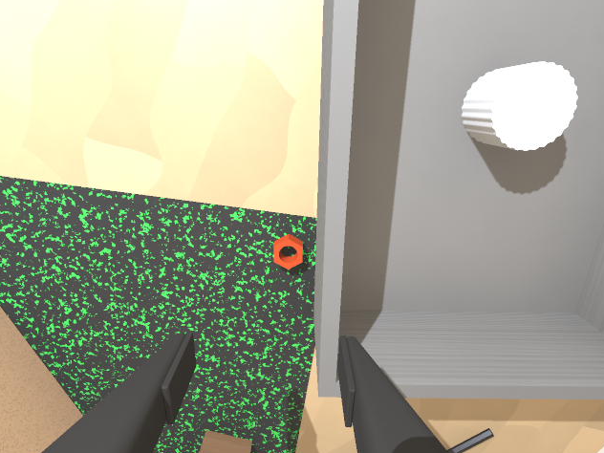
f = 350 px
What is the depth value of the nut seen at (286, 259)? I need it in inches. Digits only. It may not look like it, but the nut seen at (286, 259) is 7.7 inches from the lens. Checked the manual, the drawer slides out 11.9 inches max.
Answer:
7.7
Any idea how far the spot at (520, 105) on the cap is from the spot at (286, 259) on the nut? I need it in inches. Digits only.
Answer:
5.2
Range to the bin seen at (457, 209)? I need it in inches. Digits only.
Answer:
7.4
